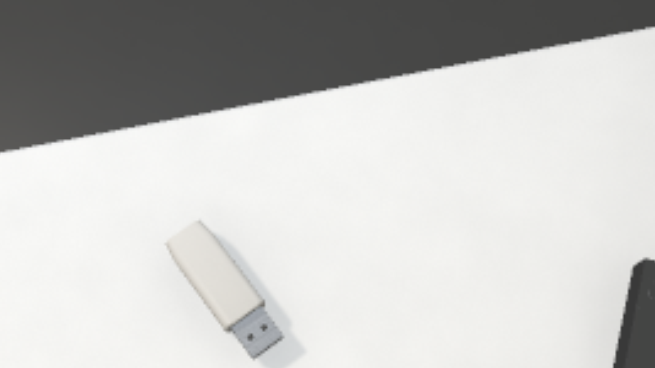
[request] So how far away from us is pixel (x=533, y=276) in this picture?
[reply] 10 inches
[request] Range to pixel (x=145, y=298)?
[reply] 9.7 inches
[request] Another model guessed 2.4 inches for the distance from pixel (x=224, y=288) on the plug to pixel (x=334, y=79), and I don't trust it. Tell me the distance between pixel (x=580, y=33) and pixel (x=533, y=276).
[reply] 41.3 inches
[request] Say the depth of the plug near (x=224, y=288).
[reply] 9.4 inches
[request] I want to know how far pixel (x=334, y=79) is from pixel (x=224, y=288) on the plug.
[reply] 37.8 inches
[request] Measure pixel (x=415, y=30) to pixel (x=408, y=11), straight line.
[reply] 1.4 inches
